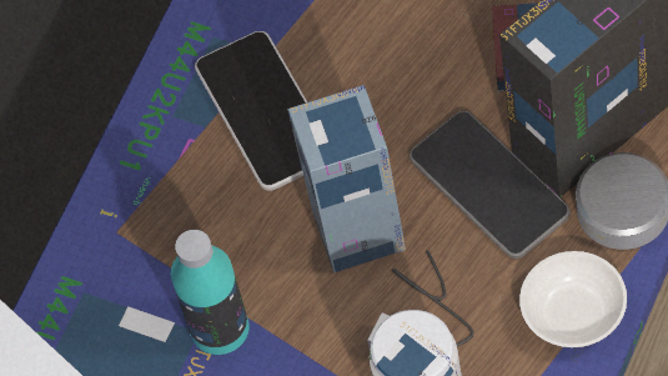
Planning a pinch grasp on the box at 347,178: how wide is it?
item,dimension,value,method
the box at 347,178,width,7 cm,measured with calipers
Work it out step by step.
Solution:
Actual span = 7.0 cm (as stated)
So the width is 7.0 cm.
